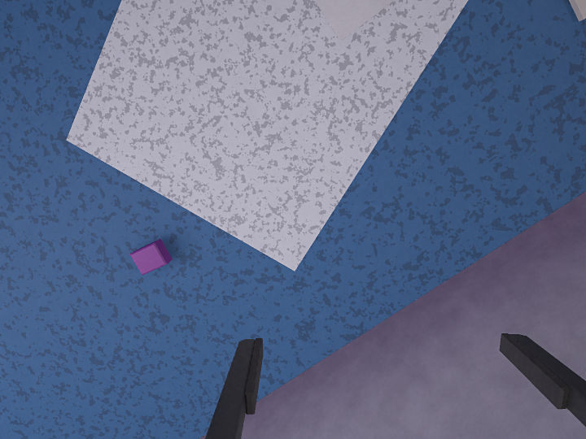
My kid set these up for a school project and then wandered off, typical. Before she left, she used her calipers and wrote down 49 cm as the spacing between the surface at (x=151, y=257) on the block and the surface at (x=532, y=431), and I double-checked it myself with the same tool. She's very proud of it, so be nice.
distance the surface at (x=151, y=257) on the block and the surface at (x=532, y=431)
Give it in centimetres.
49
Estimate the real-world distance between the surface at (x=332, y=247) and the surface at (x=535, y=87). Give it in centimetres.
26
